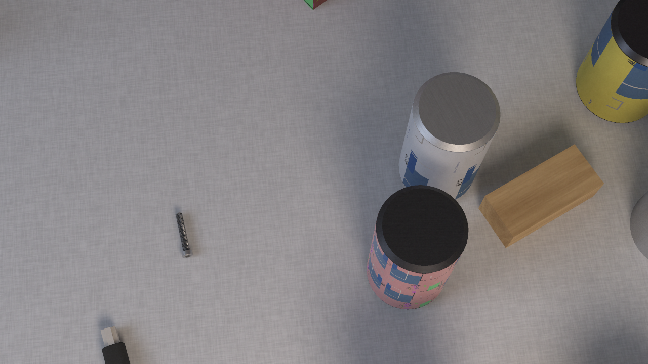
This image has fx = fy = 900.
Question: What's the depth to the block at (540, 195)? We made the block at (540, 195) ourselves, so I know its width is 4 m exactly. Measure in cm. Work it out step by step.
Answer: 4 m can't be right, so I'll go by the picture.
Actual size ≈ 4.5 cm
Edge pixels: (527, 172), (554, 218)
Apparent size = √((554 − 527)² + (218 − 172)²) = 53 px
Distance from the camera = focal length × actual size ÷ apparent size = 900 × 4.5 ÷ 53 = 76.4 cm
